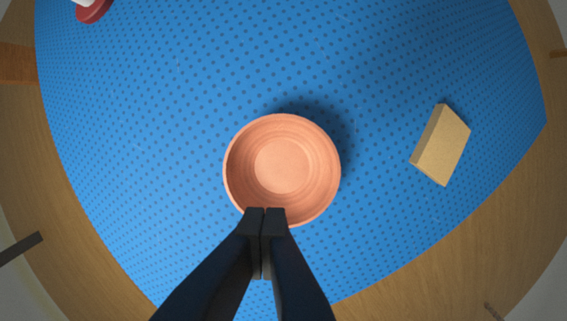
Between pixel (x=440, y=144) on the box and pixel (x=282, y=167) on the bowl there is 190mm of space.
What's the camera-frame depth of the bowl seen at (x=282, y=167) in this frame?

About 232mm.

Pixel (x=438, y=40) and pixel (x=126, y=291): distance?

About 2370mm.

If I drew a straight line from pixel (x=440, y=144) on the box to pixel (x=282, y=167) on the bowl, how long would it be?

190mm.

